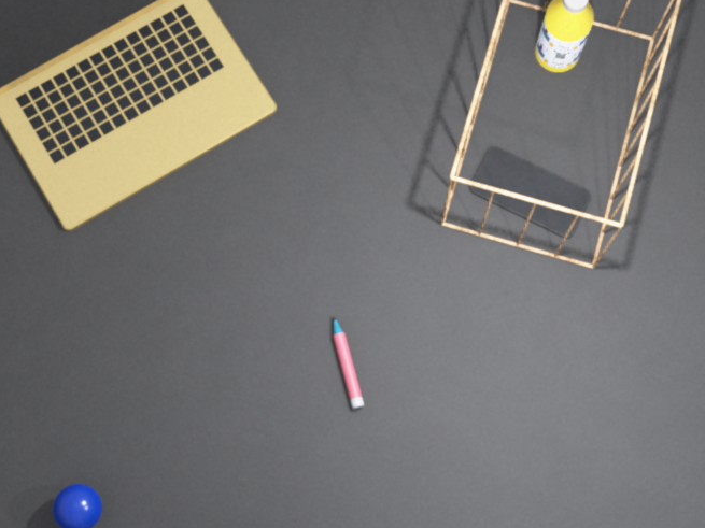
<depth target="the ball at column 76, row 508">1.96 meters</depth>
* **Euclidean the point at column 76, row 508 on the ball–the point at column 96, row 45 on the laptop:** 0.78 meters
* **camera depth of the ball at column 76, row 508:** 1.96 meters
